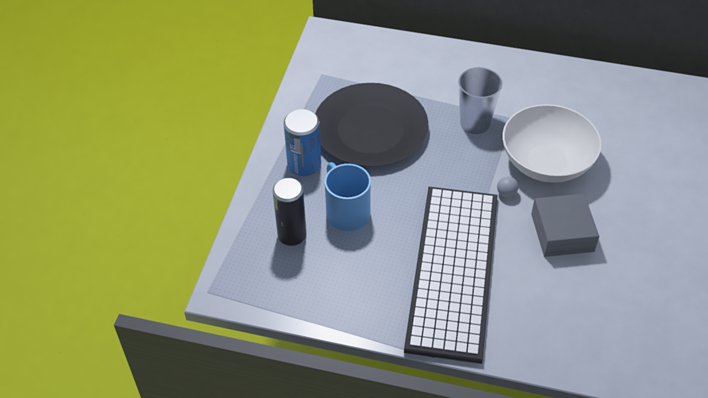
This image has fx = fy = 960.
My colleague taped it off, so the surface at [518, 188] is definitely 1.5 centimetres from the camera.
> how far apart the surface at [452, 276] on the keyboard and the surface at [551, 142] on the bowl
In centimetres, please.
It's about 39 centimetres.
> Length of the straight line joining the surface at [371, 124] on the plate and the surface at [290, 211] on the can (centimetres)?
approx 35 centimetres
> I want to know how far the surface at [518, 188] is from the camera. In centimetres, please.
It looks closer to 178 centimetres, so I'd double-check that 1.5 centimetres.
